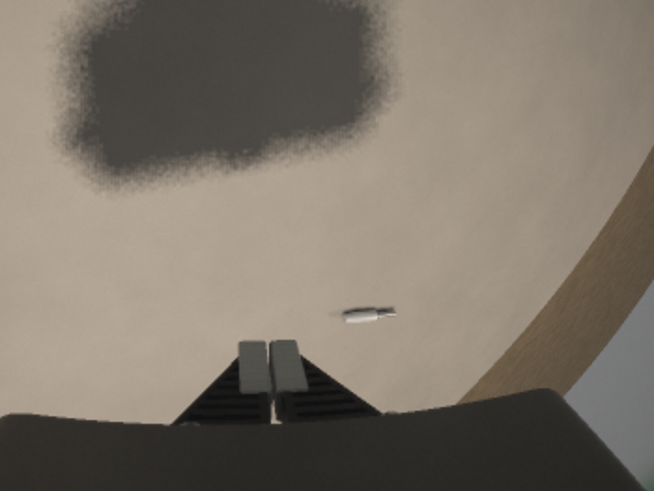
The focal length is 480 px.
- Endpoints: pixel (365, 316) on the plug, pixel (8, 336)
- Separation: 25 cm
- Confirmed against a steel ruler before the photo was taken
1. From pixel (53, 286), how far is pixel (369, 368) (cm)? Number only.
27.9
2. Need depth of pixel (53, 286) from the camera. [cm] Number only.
23.4
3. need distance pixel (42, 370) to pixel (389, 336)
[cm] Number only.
27.6
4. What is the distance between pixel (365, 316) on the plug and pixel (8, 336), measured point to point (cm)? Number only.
25
